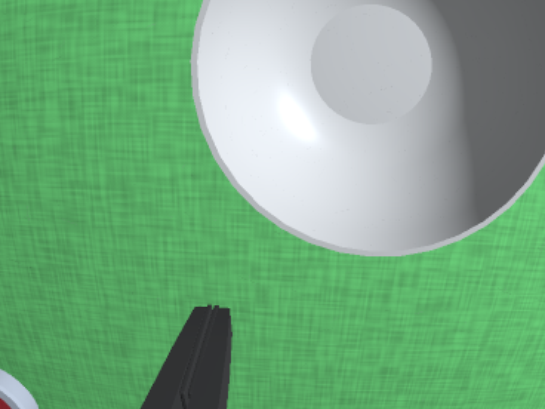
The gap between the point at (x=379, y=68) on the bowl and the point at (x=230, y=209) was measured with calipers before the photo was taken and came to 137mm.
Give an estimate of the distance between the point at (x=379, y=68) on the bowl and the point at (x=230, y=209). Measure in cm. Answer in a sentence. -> You said it's 13.7 centimeters.
